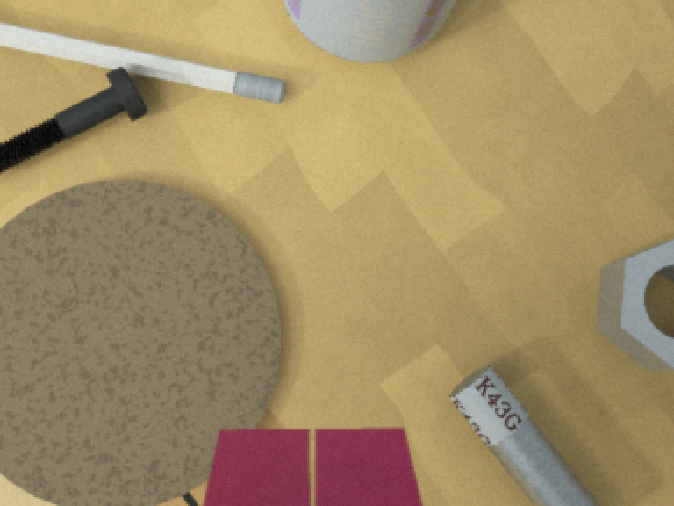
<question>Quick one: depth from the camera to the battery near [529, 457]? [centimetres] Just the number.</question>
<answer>21.5</answer>
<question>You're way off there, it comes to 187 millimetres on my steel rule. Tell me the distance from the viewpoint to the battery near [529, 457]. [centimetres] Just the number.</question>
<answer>18.7</answer>
